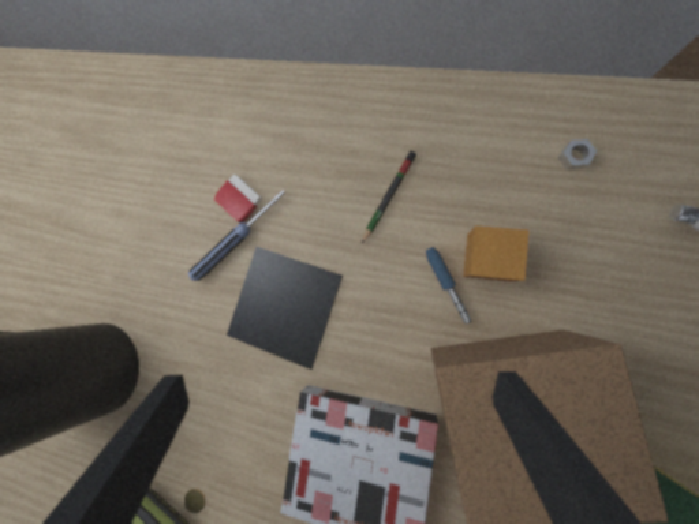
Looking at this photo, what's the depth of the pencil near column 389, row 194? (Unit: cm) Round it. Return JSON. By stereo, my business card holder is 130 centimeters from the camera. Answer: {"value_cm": 27}
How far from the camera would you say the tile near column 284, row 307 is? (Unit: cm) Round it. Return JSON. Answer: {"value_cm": 28}
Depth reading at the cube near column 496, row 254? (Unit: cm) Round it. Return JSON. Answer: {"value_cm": 22}
